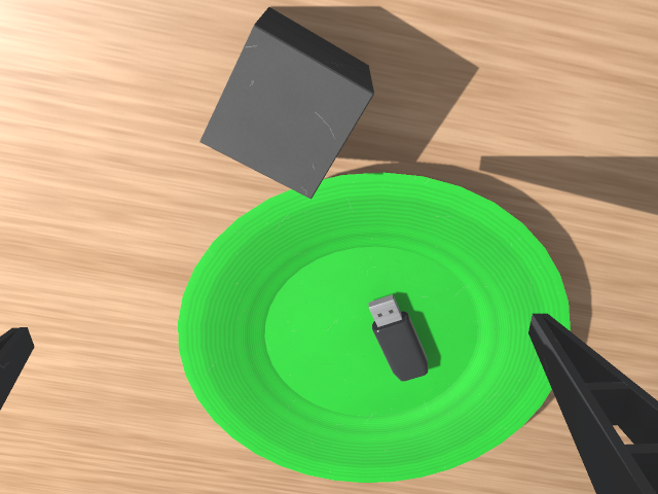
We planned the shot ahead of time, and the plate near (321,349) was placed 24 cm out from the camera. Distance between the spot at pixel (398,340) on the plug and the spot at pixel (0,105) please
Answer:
I get 16.6 cm.
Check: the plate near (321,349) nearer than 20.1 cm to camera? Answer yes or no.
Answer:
No.
